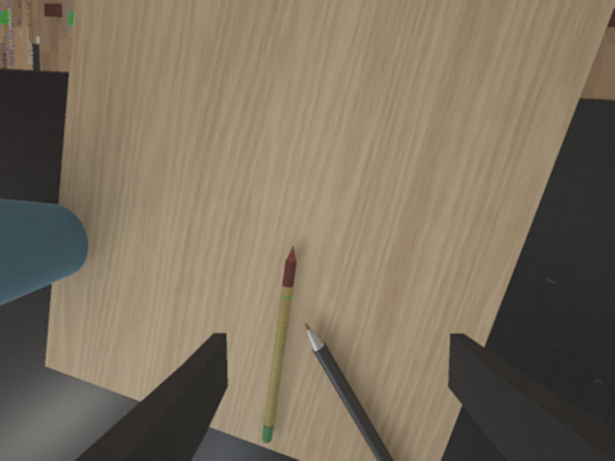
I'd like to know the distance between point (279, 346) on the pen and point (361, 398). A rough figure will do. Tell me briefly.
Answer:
Around 7 cm.
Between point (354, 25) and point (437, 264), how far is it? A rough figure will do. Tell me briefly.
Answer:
About 15 cm.
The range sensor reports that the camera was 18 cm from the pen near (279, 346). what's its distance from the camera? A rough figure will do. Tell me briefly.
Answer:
18 cm from the camera.
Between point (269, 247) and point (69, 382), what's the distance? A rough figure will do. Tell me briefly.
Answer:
22 cm
